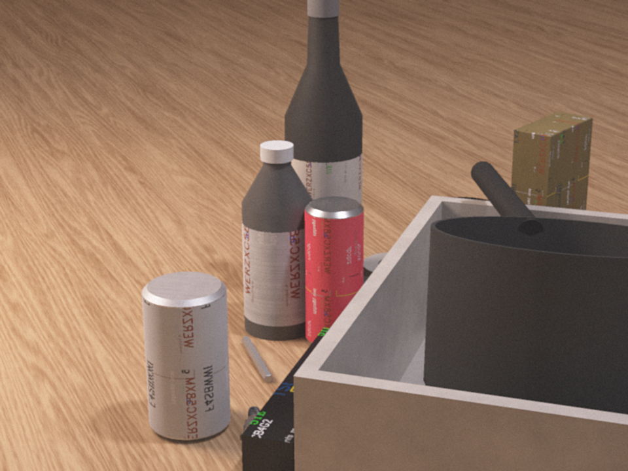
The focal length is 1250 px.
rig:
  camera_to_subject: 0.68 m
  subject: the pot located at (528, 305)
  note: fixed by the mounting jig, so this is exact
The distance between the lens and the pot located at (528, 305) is 0.68 m.
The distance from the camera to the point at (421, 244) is 0.92 m.
